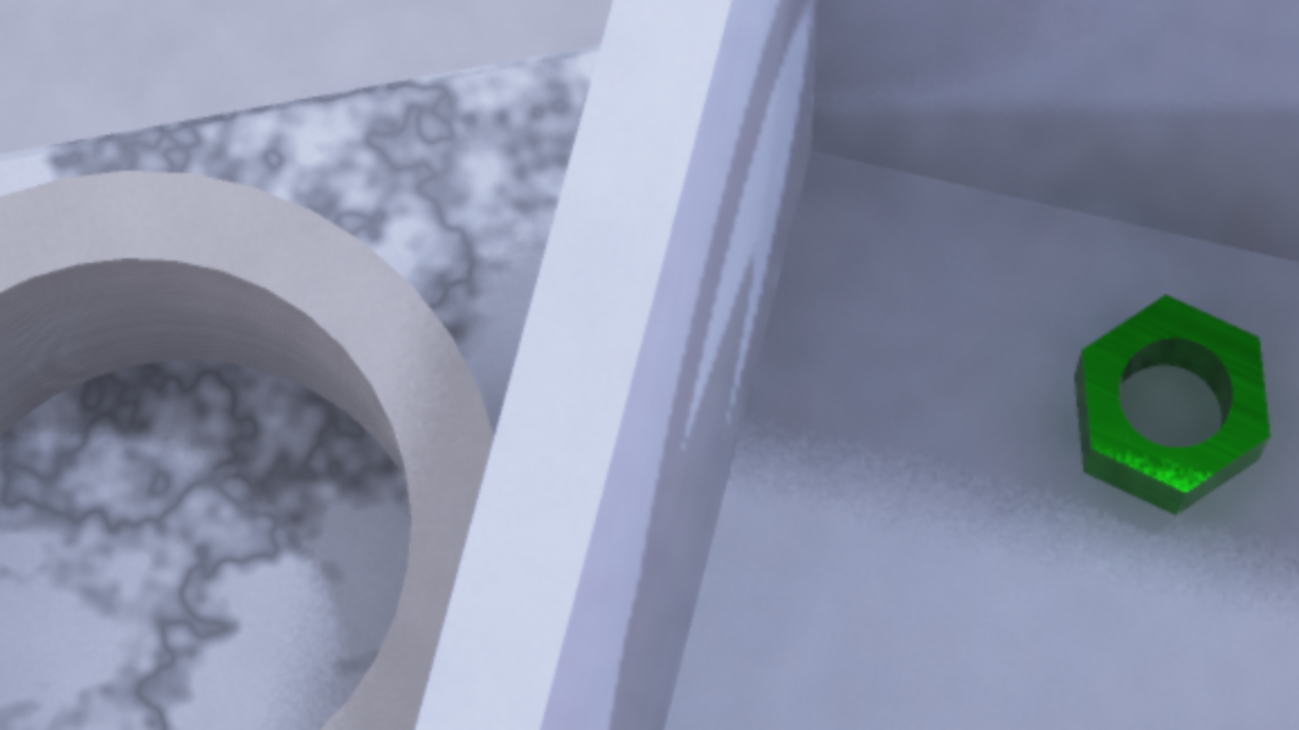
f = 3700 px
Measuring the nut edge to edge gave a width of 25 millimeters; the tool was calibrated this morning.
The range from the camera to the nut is 466 millimeters.
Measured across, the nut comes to 25 millimeters.
